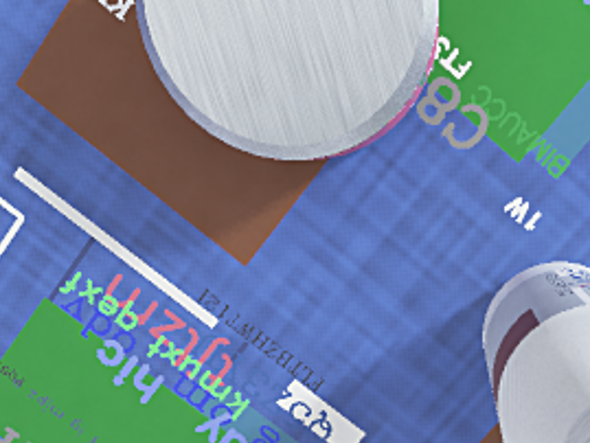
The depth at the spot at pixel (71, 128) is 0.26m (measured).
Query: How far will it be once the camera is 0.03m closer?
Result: 0.23m
